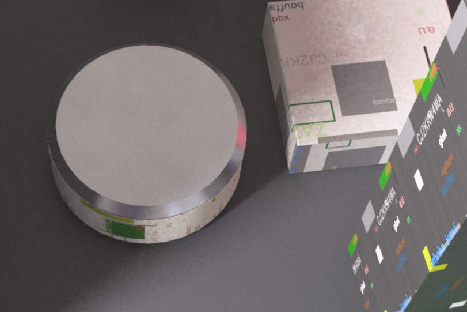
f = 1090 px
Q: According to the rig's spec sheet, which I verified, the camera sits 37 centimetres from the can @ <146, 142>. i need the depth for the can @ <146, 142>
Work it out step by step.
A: Distance = 37.0 cm, as given
No estimate is needed, so the answer is 37.0 cm.
